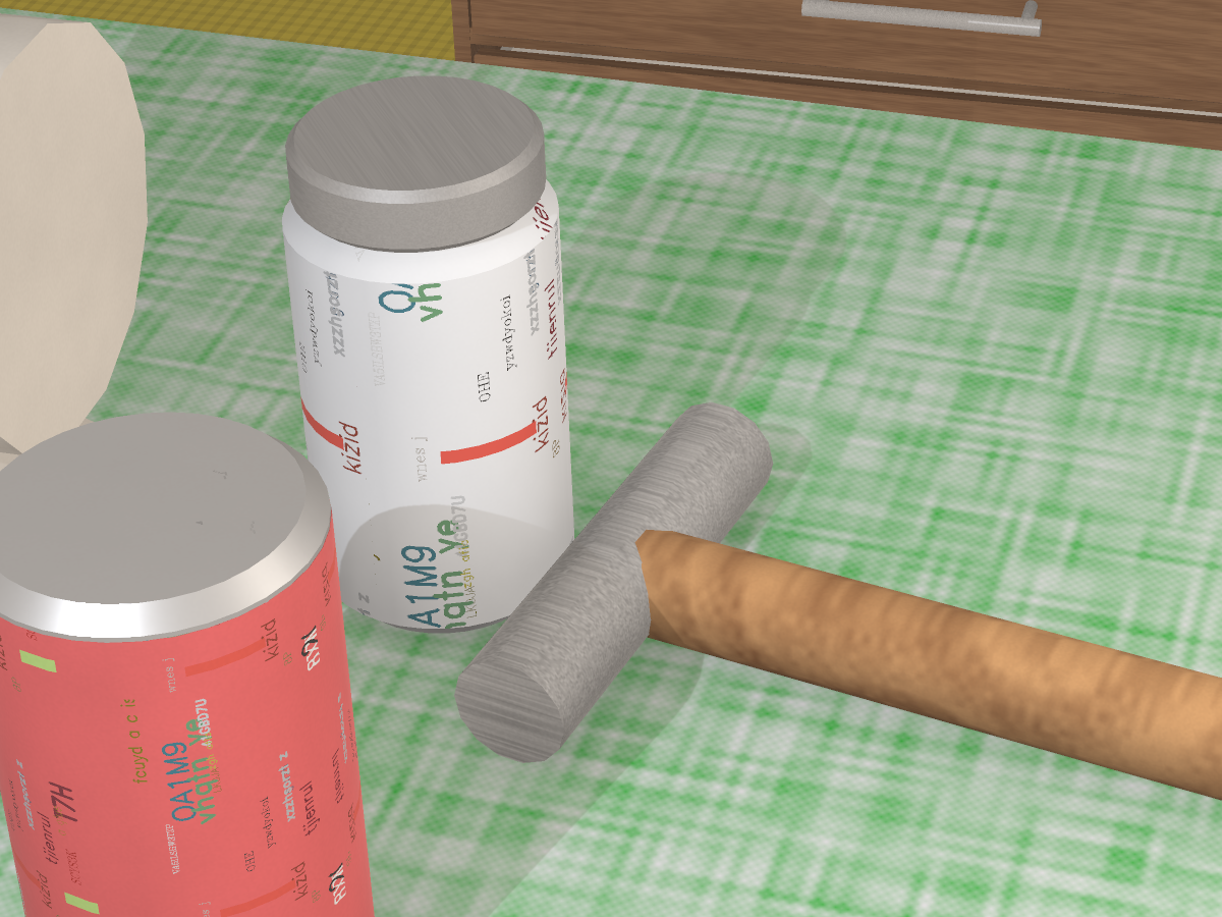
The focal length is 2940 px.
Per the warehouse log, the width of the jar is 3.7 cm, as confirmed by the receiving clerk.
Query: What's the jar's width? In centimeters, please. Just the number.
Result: 3.7
